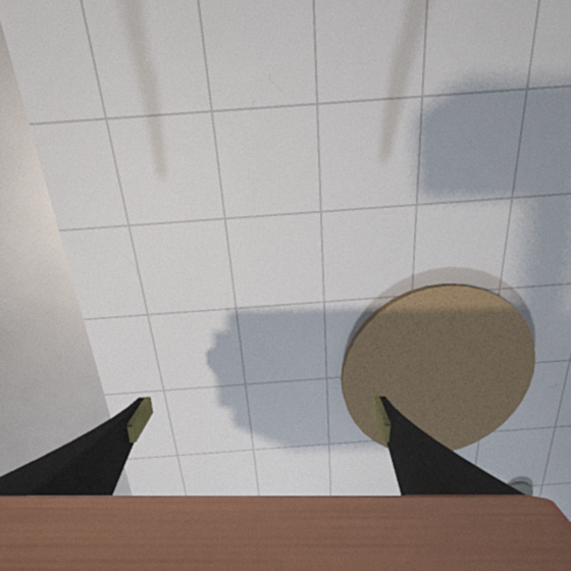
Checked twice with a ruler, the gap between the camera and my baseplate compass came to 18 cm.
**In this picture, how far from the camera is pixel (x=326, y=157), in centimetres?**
13.4

